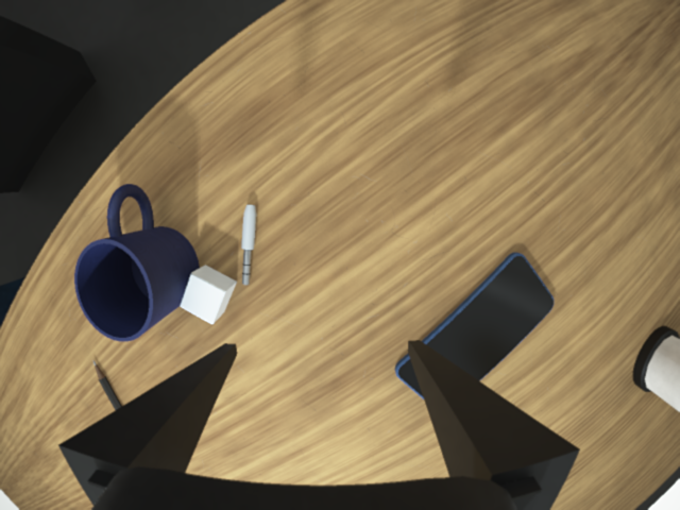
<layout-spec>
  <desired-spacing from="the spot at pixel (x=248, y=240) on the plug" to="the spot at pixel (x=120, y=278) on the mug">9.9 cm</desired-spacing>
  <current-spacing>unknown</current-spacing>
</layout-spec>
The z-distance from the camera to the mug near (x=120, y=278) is 24.5 cm.
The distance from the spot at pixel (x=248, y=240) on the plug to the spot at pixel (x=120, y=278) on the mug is 12.2 cm.
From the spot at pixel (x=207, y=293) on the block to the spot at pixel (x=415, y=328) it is 17.4 cm.
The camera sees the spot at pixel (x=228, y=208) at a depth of 25.9 cm.
